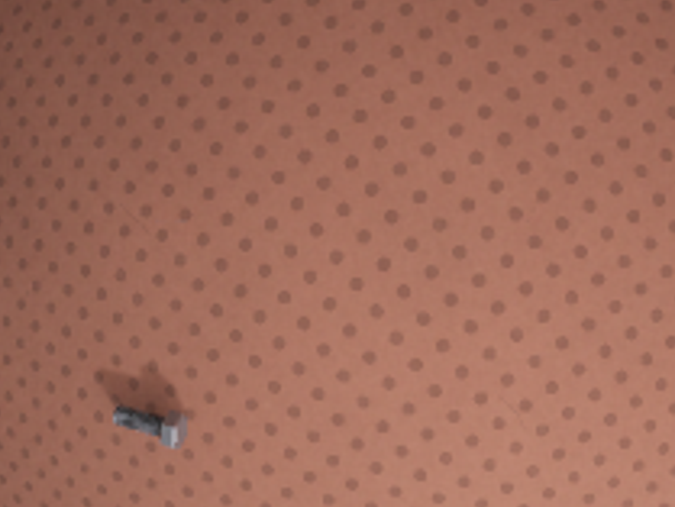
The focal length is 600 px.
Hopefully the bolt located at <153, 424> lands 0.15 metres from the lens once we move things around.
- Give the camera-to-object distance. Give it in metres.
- 0.197 metres
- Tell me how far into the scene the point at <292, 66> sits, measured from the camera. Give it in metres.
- 0.193 metres
